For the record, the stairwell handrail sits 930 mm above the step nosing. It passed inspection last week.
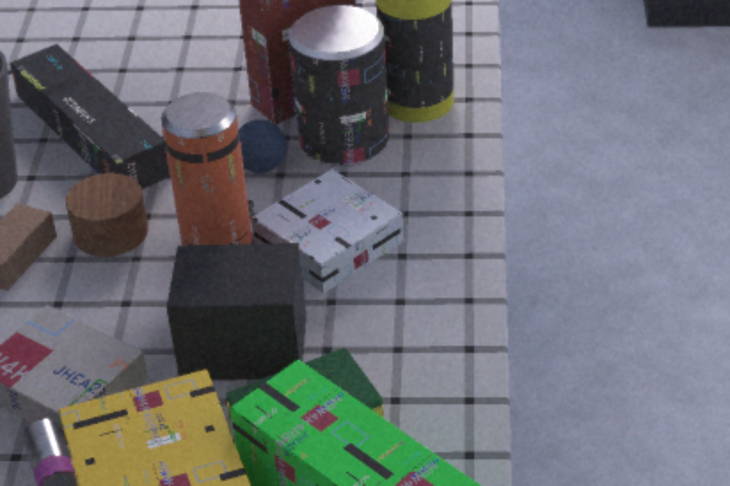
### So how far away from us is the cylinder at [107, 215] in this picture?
1238 mm.

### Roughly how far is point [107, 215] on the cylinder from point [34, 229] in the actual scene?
58 mm.

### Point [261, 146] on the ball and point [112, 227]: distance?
138 mm.

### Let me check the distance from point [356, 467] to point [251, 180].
420 mm.

